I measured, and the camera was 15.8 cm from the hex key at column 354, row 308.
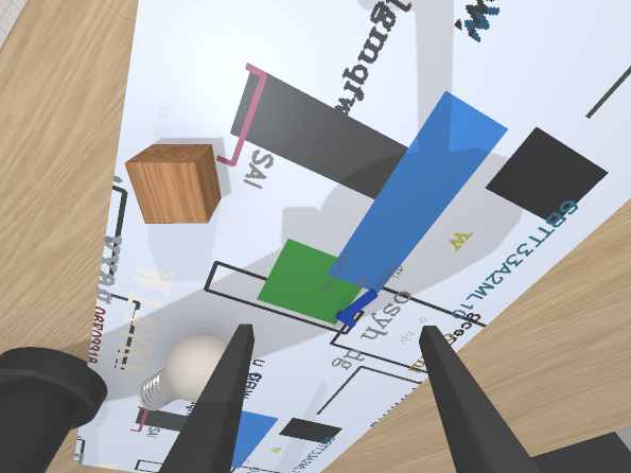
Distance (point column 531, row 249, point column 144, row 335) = 20.9 cm
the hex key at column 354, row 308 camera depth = 15.8 cm
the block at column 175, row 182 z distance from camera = 10 cm
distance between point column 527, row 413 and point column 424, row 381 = 10.1 cm
